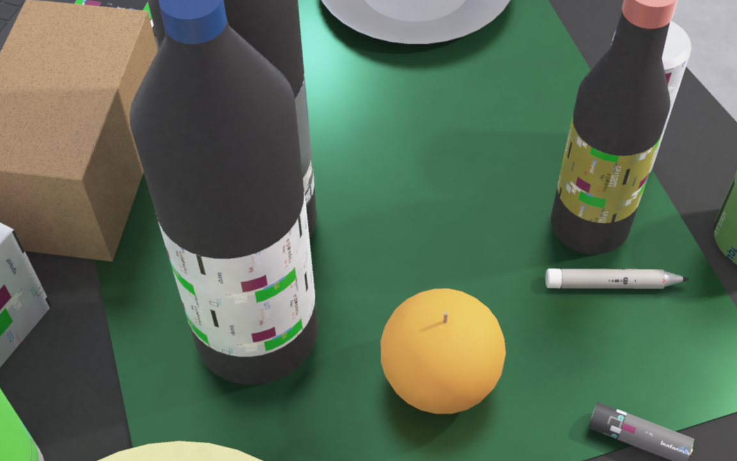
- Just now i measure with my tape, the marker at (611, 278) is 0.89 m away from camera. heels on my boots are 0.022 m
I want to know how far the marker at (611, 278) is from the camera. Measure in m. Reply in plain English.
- The camera sees the marker at (611, 278) at a depth of 0.89 m.
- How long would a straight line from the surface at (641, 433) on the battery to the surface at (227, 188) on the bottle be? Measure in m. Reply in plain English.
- Between the surface at (641, 433) on the battery and the surface at (227, 188) on the bottle, the distance is 0.38 m.
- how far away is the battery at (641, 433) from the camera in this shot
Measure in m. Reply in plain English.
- Measured from the camera, the battery at (641, 433) is 0.803 m away.
